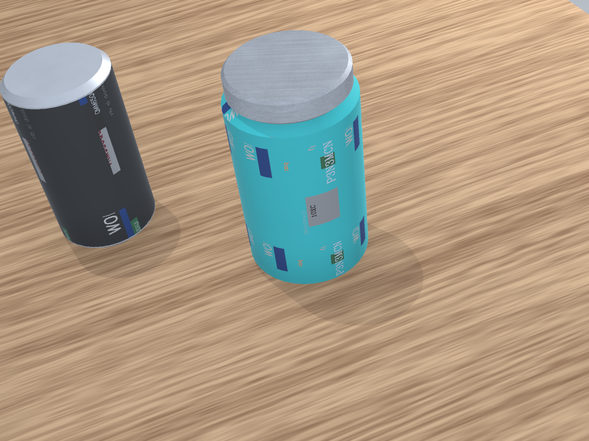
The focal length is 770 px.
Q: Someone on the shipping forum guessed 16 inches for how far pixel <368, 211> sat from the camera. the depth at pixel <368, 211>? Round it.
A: 20 inches
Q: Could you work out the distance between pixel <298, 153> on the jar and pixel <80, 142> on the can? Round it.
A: 6 inches
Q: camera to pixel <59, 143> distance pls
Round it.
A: 18 inches
